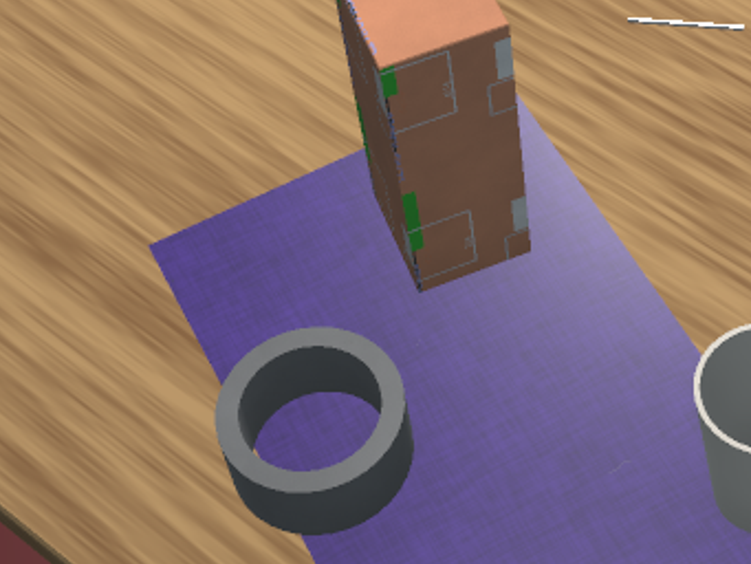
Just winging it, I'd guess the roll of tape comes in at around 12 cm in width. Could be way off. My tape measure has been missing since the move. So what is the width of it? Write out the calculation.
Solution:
Distance ≈ 106.6 cm
Edges: (227, 460), (405, 401)
Size in the image = √((405 − 227)² + (460 − 401)²) = 188 px
Focal length ≈ 2030 px
Physical size = distance × size in the image / focal length = 106.6 × 188 / 2030 = 9.9 cm
